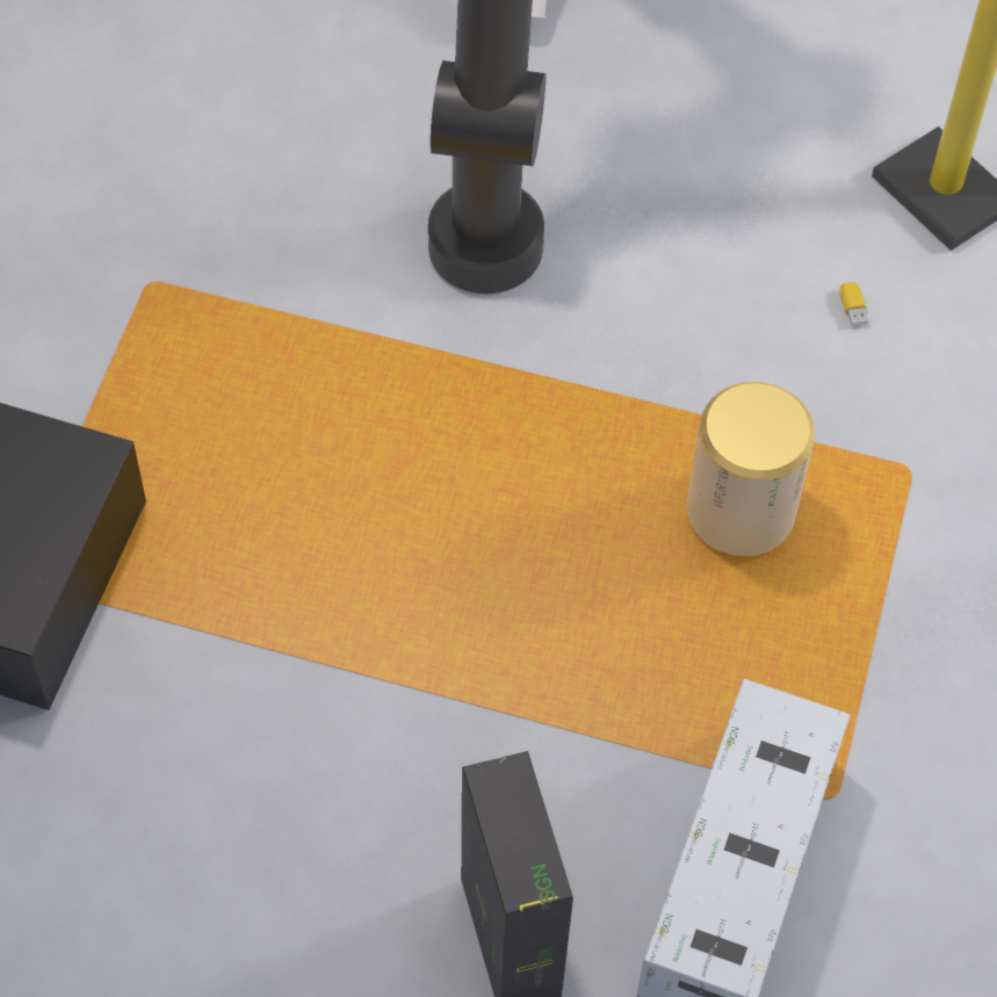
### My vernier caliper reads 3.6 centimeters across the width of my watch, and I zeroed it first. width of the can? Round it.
7 centimeters.

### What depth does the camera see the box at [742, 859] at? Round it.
143 centimeters.

